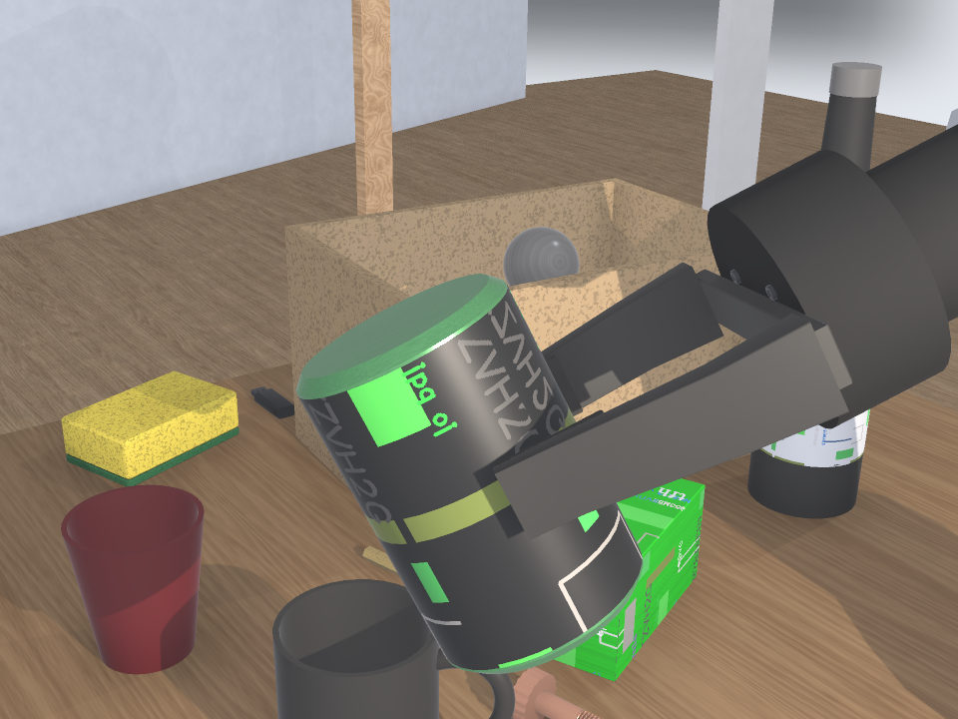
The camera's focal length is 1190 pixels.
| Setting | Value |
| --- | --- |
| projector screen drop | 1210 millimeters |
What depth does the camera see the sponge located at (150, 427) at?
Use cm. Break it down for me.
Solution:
Actual size ≈ 13.0 cm
Edge pixels: (70, 463), (236, 393)
Size in the image = sqrt((236 - 70)^2 + (463 - 393)^2) = 180 px
Distance from the camera = focal length * actual size / size in the image = 1190 * 13.0 / 180 = 85.9 cm
